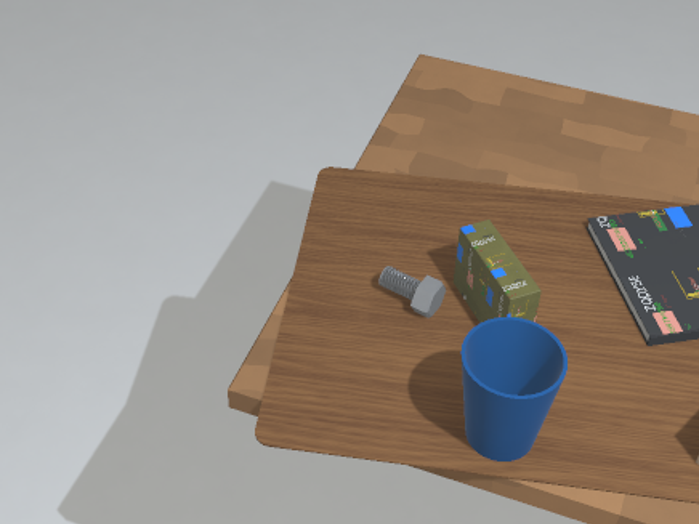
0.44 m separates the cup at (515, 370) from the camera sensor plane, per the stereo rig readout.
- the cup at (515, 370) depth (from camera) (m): 0.44
